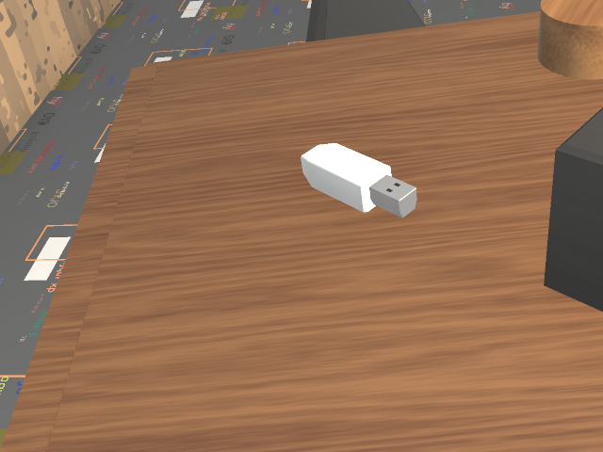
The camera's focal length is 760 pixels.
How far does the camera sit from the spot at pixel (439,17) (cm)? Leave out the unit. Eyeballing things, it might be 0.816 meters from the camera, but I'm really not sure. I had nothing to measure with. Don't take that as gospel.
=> 96.4
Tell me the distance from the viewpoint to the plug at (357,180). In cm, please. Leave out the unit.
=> 22.9
